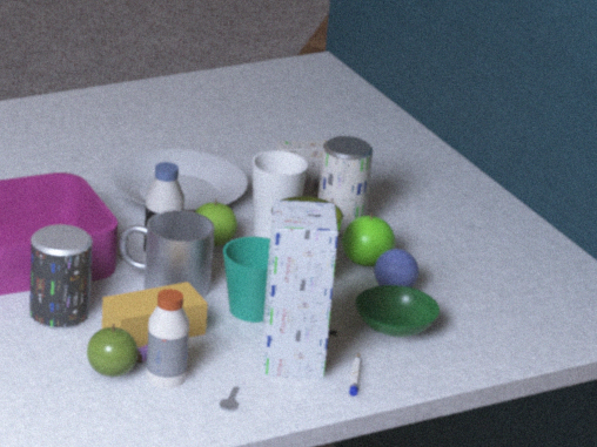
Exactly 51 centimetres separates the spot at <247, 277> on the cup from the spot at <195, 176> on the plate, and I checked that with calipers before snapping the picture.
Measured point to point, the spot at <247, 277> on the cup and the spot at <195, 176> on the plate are 51 centimetres apart.
